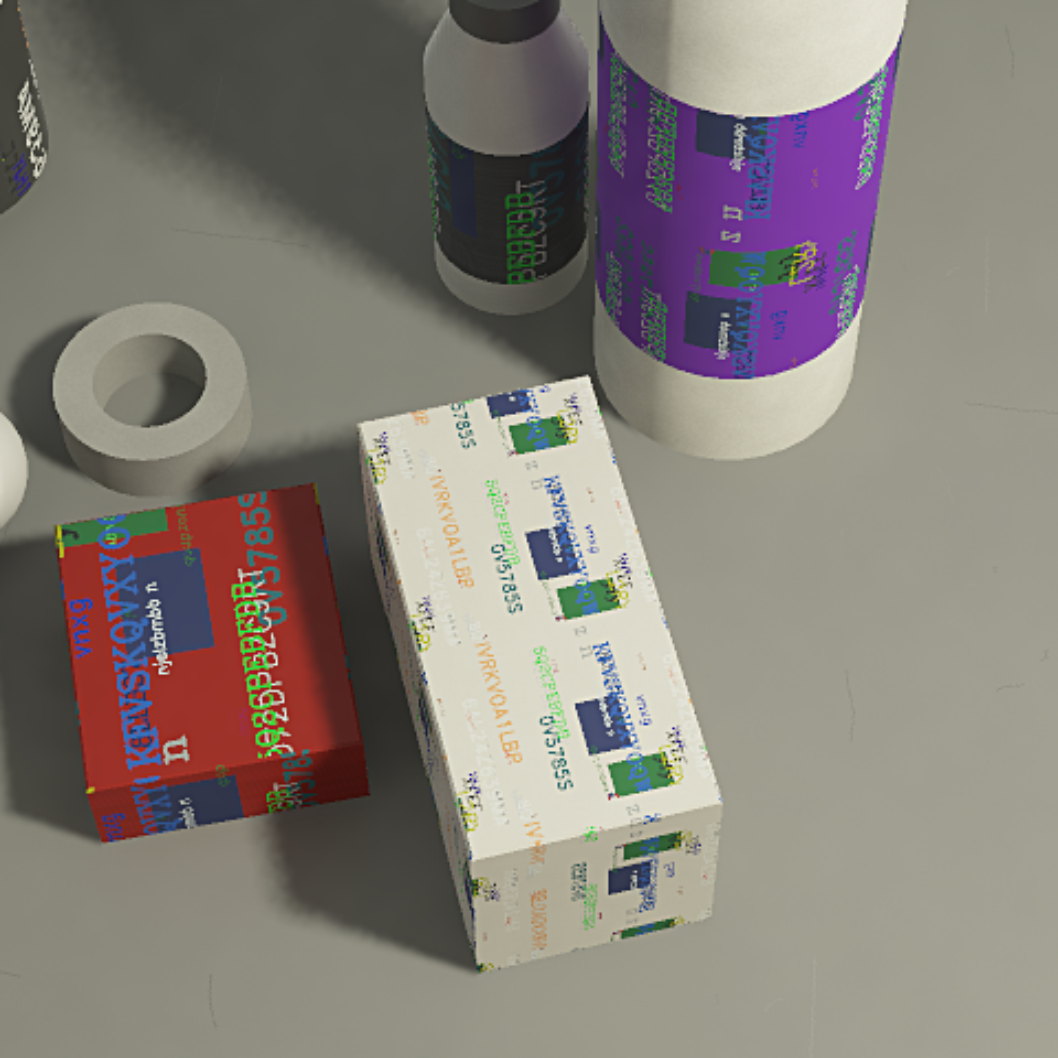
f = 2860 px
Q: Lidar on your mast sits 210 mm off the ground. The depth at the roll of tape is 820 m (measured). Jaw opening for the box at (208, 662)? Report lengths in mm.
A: 70 mm
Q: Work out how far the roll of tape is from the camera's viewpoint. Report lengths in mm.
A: I think there's been a mix-up: it looks like 818 mm, not 820 m.
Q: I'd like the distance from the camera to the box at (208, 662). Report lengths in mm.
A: 742 mm
